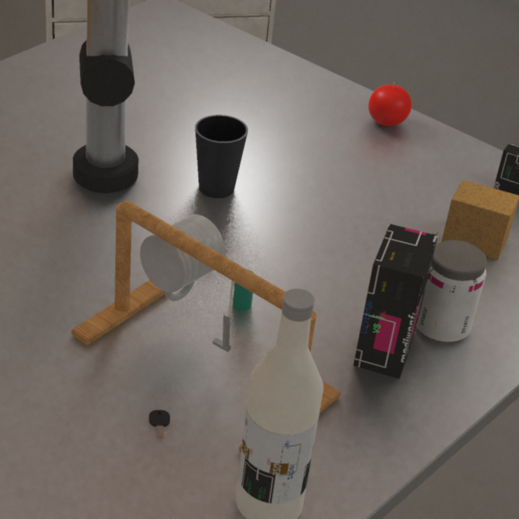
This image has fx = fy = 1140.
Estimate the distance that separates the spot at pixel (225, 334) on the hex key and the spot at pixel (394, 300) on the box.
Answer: 20.8 centimetres.
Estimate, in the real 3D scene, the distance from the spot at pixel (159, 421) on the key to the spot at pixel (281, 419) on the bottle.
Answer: 25.6 centimetres.
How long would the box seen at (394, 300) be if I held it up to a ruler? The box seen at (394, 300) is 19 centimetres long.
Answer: 19 centimetres.
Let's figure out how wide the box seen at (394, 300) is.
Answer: 6.5 centimetres.
